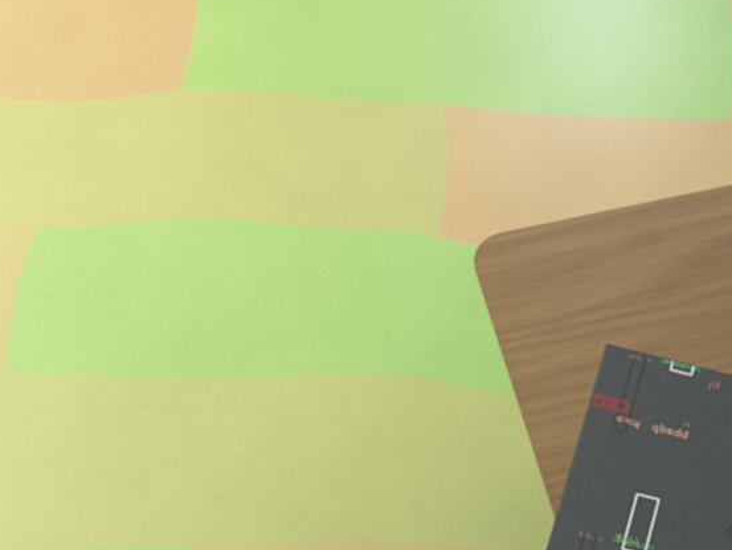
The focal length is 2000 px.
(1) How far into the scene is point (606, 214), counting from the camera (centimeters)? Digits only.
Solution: 68.1
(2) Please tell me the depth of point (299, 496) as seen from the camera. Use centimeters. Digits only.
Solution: 62.4
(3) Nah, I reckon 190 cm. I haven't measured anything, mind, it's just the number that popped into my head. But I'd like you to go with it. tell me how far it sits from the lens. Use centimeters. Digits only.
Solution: 62.4
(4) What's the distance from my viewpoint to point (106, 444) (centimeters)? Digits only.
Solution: 63.7
